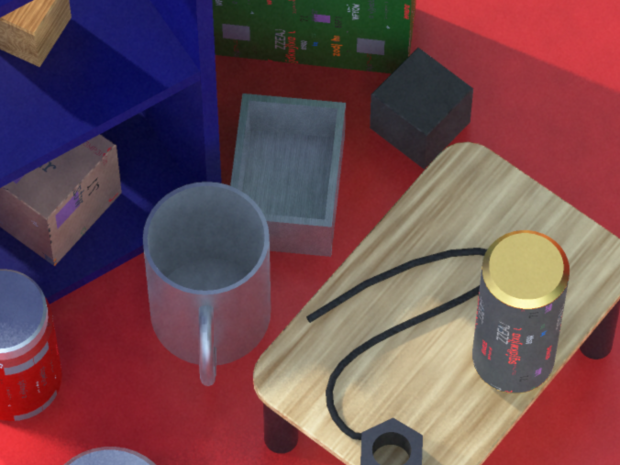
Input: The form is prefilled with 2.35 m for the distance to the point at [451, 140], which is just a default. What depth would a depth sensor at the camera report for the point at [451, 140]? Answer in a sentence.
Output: It's about 2.19 m away.
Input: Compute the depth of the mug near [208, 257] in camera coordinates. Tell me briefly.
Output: Close to 2.14 m.
